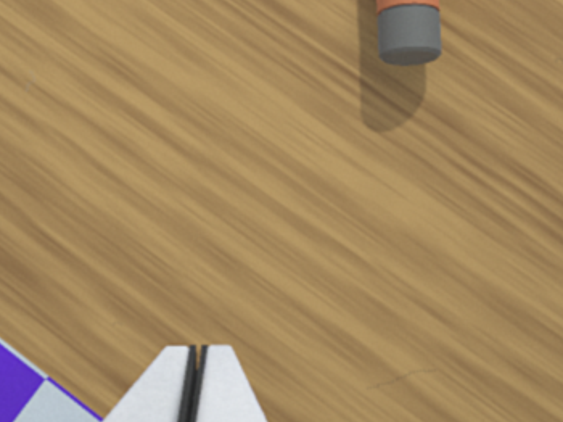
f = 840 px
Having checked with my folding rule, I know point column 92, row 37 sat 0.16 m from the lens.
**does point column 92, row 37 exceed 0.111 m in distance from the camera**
yes

